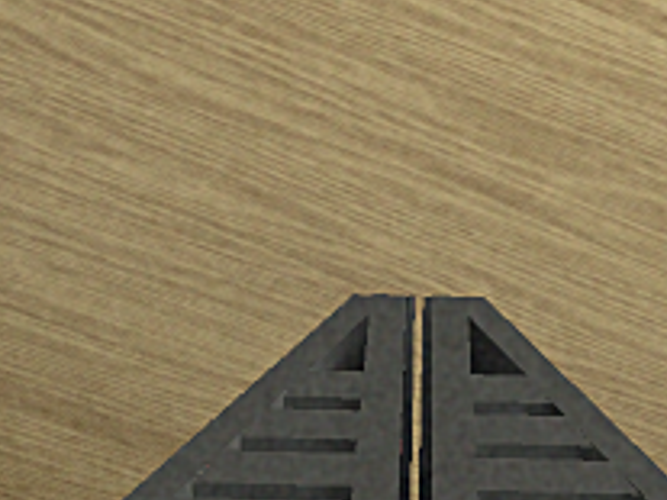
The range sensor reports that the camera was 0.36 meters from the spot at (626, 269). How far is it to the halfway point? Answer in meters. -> 0.18 meters
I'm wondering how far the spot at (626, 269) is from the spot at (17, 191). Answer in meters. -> 0.188 meters
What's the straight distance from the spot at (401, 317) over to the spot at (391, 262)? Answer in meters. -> 0.279 meters
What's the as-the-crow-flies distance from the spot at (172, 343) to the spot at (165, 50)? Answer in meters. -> 0.104 meters
